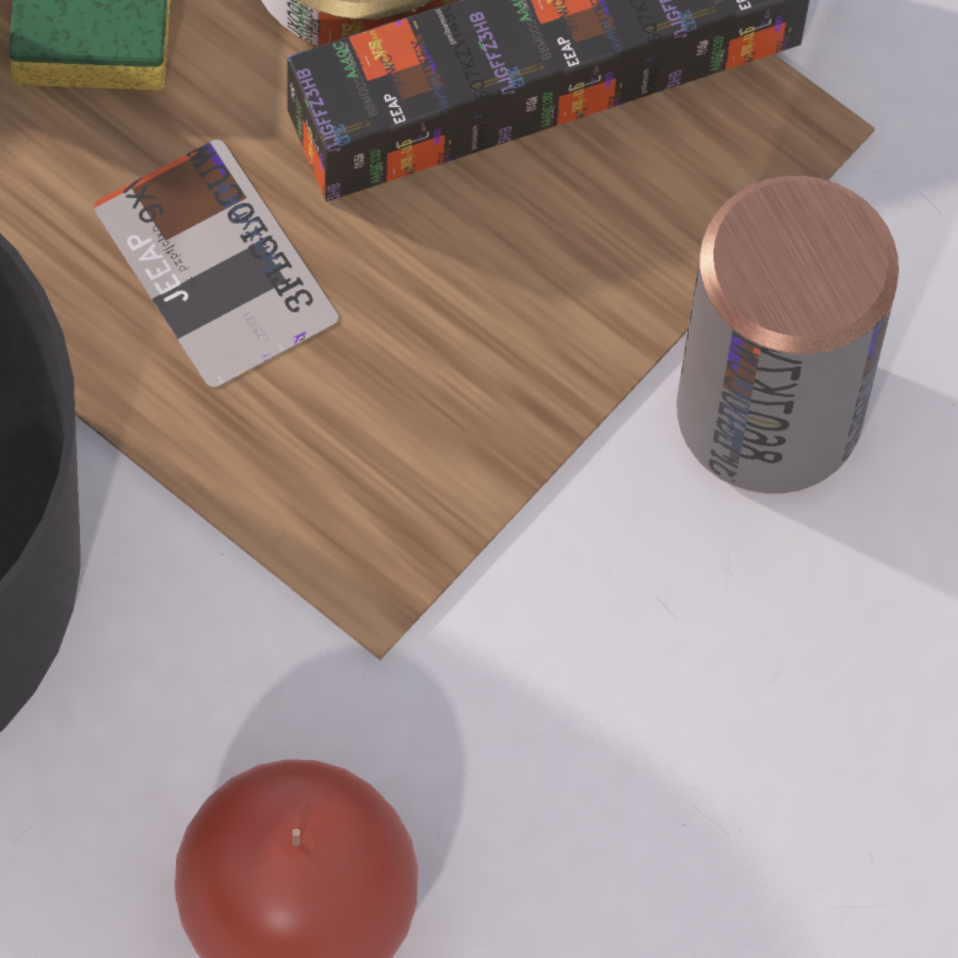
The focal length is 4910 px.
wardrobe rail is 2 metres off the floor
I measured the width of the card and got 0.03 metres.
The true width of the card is 0.03 metres.
